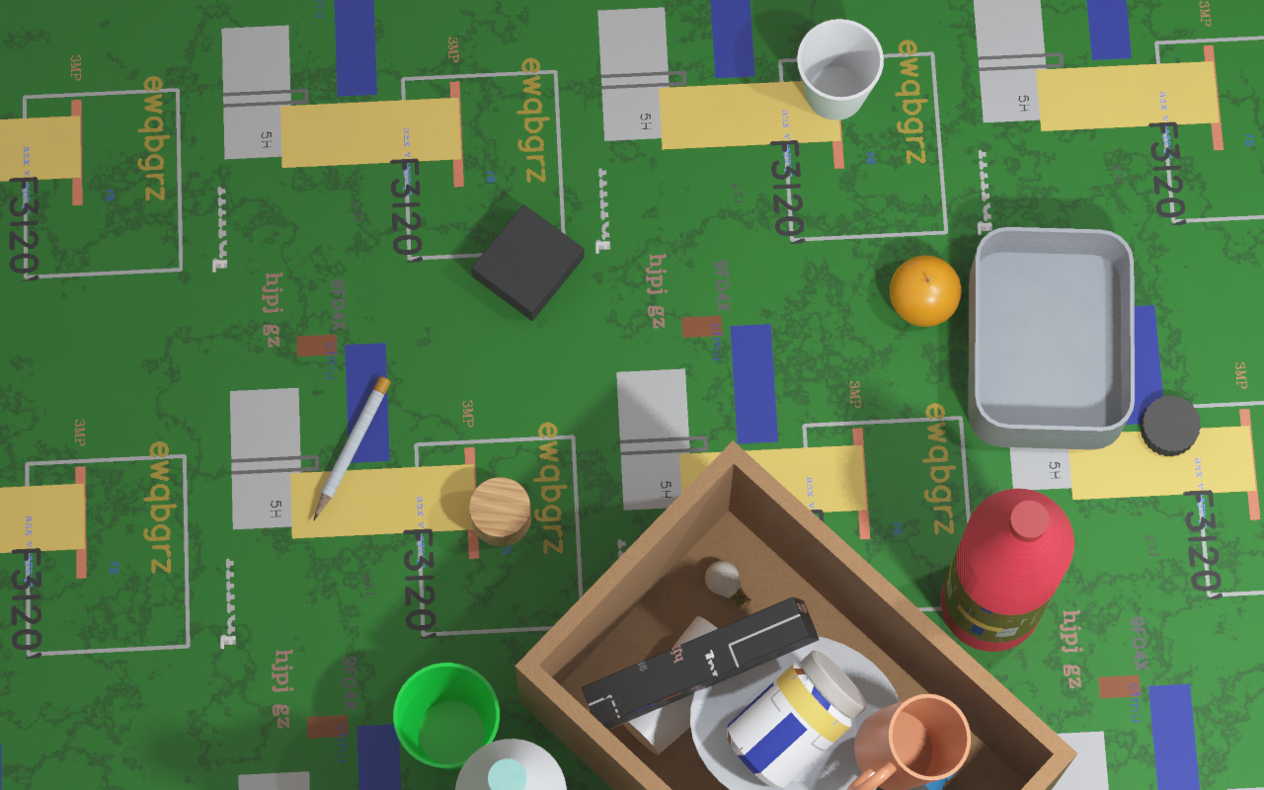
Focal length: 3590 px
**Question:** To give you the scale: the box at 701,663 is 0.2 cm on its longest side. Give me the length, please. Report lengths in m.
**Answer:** I think there's been a mix-up: it looks like 0.2 m, not 0.2 cm.

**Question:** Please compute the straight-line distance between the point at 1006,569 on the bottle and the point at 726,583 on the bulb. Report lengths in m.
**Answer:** 0.32 m

